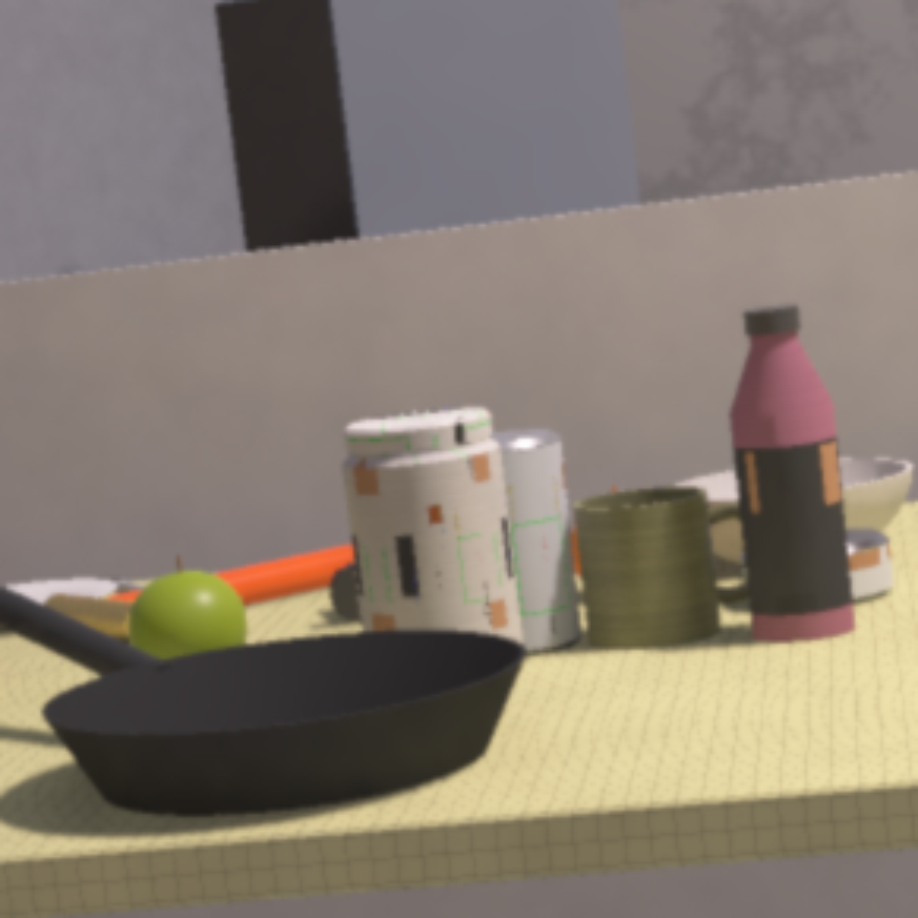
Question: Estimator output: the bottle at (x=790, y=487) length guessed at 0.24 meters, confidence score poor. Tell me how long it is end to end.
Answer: 0.18 meters

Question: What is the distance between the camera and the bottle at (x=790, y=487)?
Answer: 1.69 meters

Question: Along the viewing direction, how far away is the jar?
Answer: 1.68 meters

